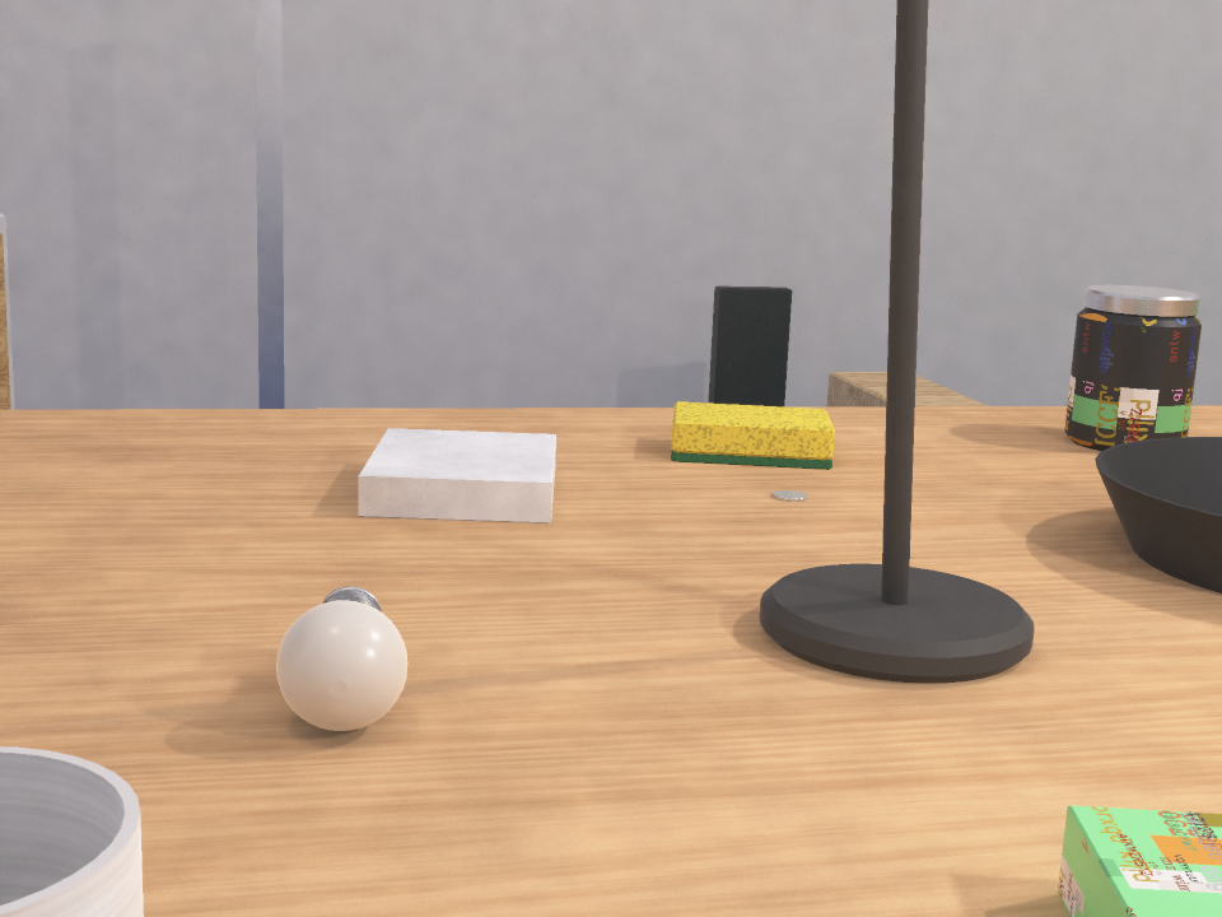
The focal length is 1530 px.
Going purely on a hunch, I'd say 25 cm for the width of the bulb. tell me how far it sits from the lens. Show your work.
Physical span ≈ 4.6 cm
Edge pixels: (289, 706), (393, 626)
Span in the image = √((393 - 289)² + (706 - 626)²) = 131 px
Depth = focal length × physical span / span in the image = 1530 × 4.6 / 131 = 53.7 cm
